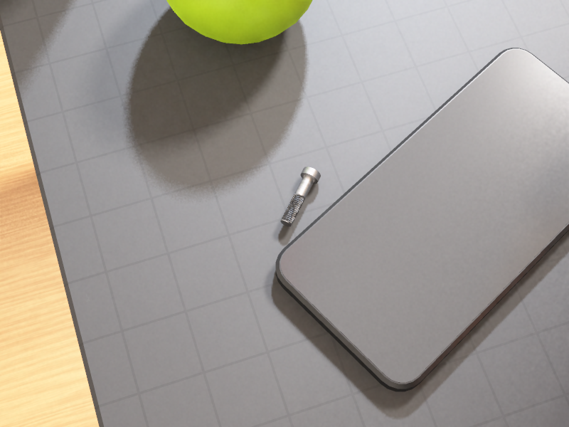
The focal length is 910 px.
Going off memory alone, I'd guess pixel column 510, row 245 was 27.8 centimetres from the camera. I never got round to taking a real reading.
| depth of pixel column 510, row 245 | 35.3 centimetres. |
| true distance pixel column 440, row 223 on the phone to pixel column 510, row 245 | 2.8 centimetres. |
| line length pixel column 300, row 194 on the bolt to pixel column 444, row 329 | 7.7 centimetres. |
